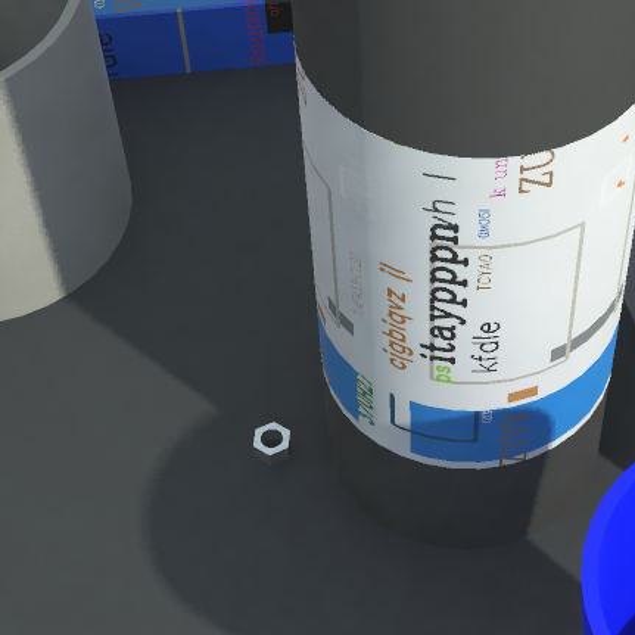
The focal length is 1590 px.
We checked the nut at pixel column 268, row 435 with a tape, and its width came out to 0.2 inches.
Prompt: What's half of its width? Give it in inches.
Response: That comes to 0.1 inches.

